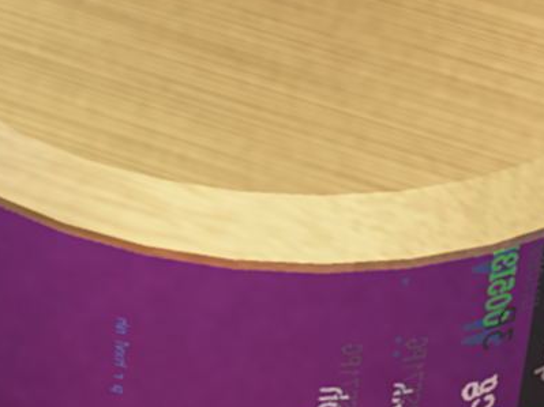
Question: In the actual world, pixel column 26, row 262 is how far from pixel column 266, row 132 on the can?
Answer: ~23 millimetres

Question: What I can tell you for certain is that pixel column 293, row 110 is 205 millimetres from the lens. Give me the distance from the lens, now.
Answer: 205 millimetres

